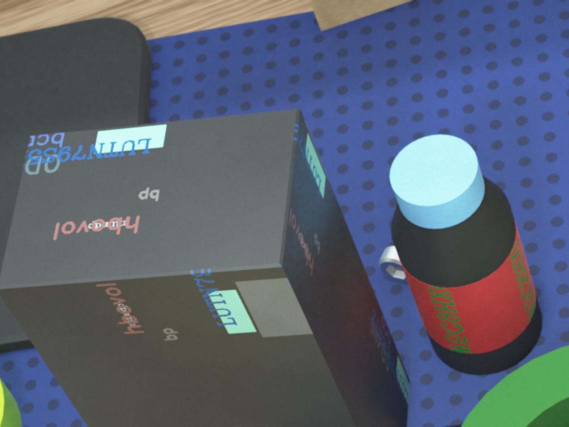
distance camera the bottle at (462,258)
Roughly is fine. 66 cm
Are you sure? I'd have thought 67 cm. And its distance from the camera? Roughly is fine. 66 cm
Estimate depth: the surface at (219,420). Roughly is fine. 64 cm
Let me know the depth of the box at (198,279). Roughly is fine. 57 cm
